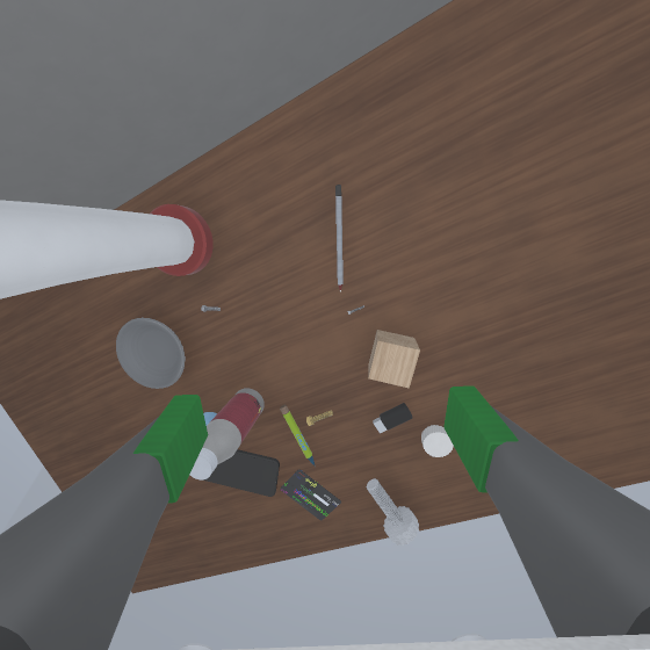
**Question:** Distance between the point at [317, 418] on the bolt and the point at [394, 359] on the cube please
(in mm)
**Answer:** Measured point to point, the point at [317, 418] on the bolt and the point at [394, 359] on the cube are 154 millimeters apart.

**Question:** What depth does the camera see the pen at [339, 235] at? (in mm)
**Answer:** Along the camera's viewing axis, the pen at [339, 235] is 373 millimeters out.

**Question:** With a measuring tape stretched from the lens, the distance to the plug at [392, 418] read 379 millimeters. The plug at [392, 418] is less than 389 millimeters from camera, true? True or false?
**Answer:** True

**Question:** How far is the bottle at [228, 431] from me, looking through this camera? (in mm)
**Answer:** Relative to the camera, the bottle at [228, 431] sits at a depth of 330 millimeters.

